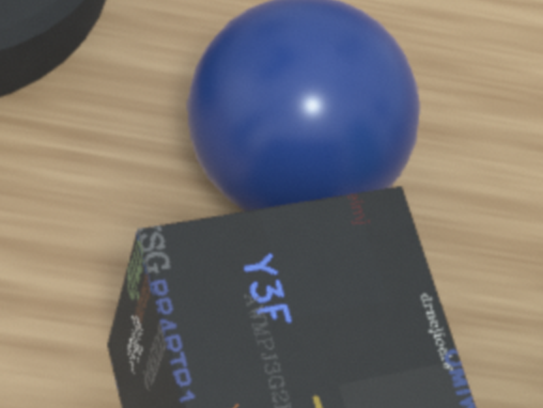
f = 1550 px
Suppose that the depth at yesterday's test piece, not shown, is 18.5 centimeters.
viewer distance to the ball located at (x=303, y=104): 41.1 centimeters
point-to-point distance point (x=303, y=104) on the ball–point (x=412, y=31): 10.7 centimeters
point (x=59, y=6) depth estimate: 44.5 centimeters
